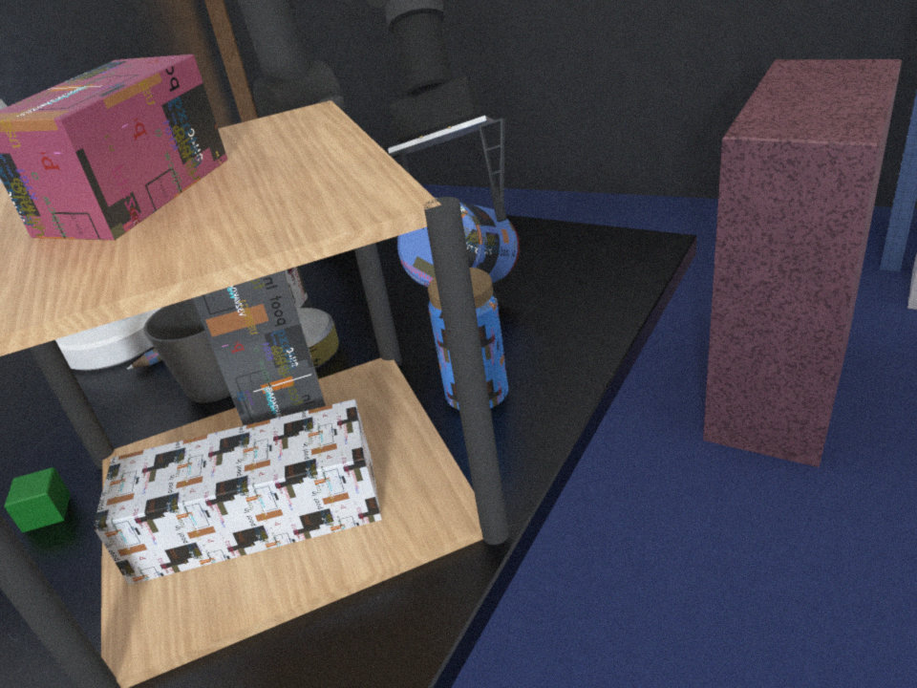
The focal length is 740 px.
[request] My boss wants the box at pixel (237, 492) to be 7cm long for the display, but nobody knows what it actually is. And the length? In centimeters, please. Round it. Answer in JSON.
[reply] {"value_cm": 20}
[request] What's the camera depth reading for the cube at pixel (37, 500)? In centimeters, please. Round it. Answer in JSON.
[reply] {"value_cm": 64}
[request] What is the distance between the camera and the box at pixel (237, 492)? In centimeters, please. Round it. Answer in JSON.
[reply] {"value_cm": 54}
